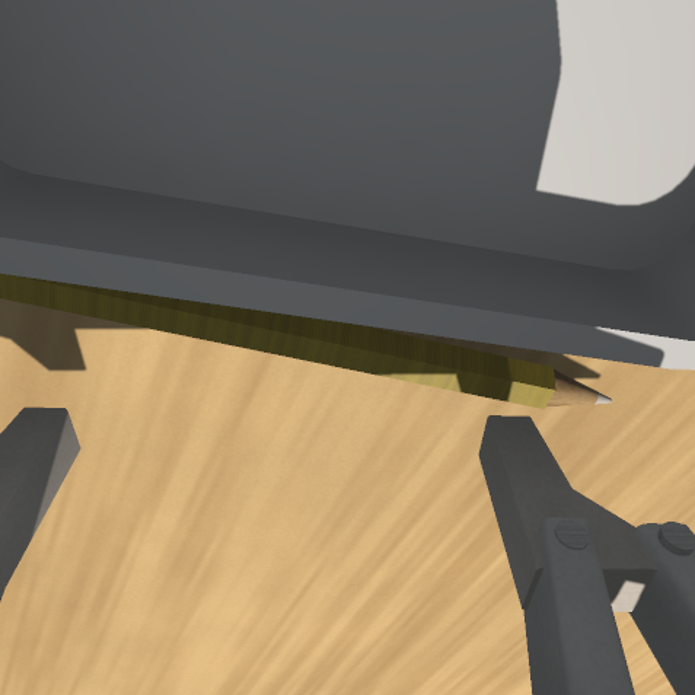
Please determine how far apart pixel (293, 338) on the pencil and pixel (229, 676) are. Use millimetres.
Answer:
146 mm
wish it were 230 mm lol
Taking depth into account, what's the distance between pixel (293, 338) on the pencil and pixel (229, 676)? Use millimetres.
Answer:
146 mm
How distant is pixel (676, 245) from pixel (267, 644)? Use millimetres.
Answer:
162 mm
